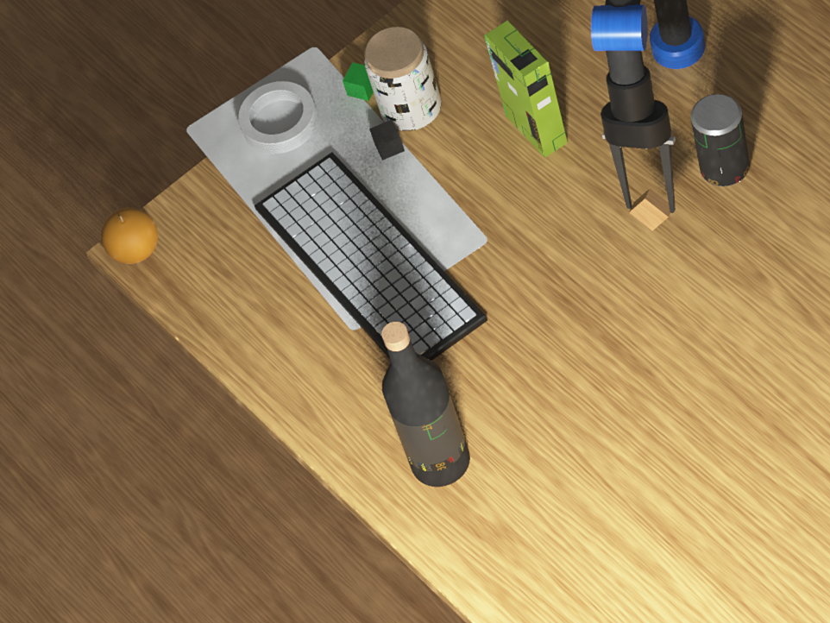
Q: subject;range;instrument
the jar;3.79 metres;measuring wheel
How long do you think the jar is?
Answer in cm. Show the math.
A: Depth = 379.0 cm, as given
Edges: (386, 28), (418, 127)
Apparent size = √((418 - 386)² + (127 - 28)²) = 104 px
Focal length ≈ 2820 px
Physical size = depth · apparent size / focal length = 379.0 · 104 / 2820 = 14.0 cm
